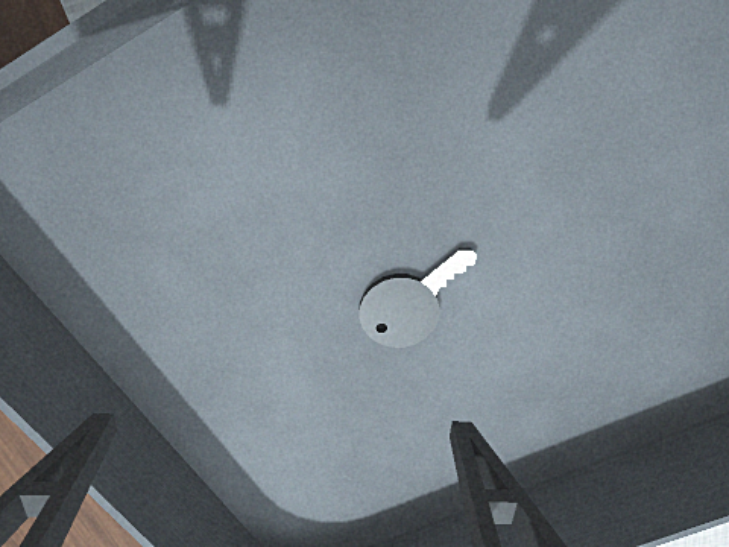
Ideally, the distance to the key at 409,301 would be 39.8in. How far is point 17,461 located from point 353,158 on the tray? 7.4in
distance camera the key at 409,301 7.3in
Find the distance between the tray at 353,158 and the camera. 6.5in
